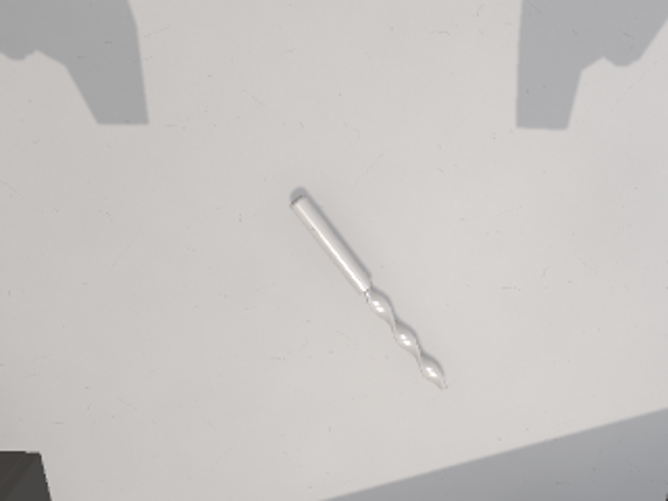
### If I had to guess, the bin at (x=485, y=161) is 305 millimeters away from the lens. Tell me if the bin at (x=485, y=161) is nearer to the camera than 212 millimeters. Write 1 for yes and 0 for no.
1

